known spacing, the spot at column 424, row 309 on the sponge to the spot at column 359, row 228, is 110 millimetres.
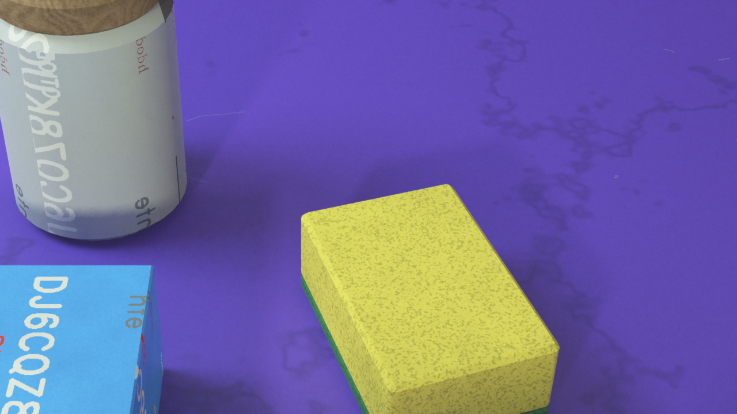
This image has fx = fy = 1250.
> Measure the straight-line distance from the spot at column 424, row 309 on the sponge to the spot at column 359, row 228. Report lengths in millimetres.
110
